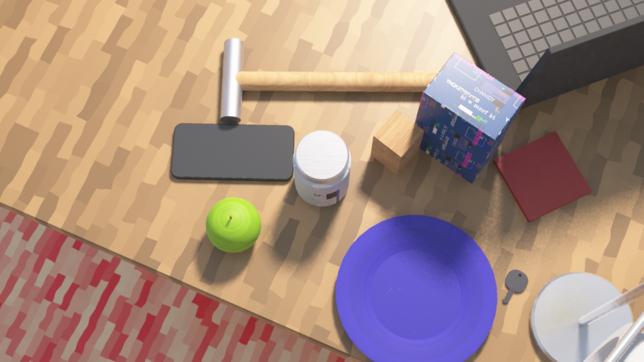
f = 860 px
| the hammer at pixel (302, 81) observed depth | 44 in |
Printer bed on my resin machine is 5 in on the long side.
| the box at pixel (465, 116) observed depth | 38 in |
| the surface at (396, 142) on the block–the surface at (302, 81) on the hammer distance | 6 in |
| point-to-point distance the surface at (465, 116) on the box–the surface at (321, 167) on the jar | 7 in |
